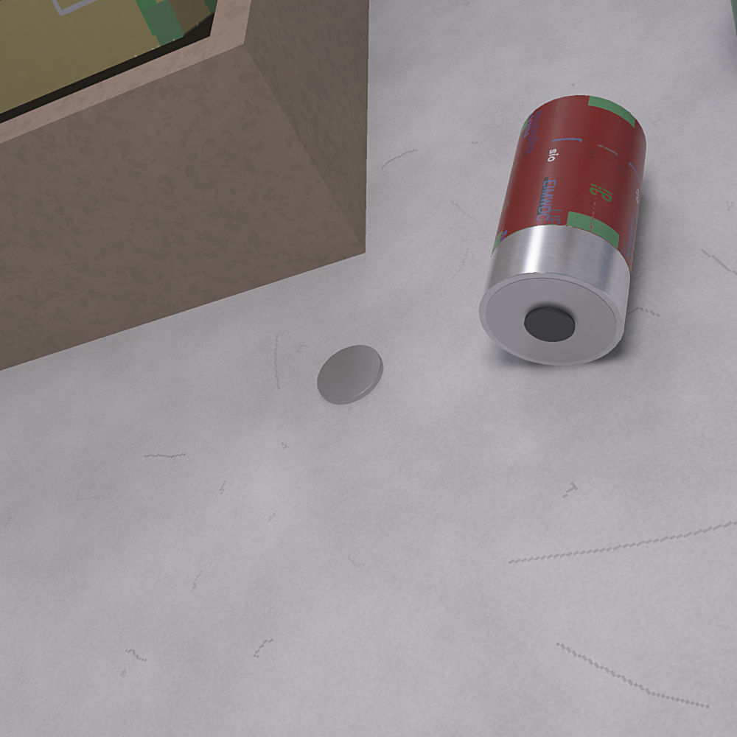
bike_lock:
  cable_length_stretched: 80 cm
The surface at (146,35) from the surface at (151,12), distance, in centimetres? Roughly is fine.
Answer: 1
